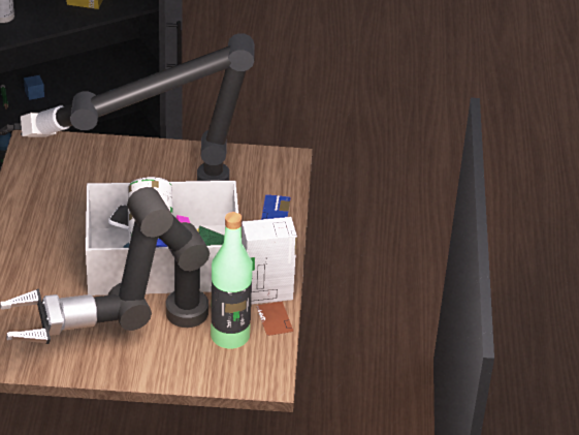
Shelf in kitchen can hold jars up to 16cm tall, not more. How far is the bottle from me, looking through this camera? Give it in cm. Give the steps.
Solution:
True size ≈ 7.3 cm
Opposite edges: (211, 279), (250, 280)
Apparent size = sqrt((250 - 211)^2 + (280 - 279)^2) = 39 px
Focal length ≈ 1610 px
Distance = focal length * true size / apparent size = 1610 * 7.3 / 39 = 301.4 cm
